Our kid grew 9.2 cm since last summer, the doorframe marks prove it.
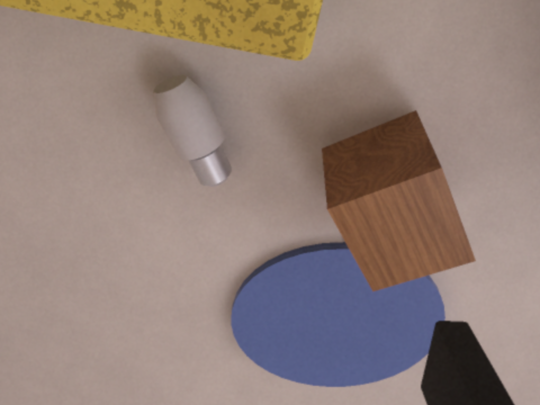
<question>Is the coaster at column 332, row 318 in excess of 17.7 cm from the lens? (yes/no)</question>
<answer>Yes.</answer>
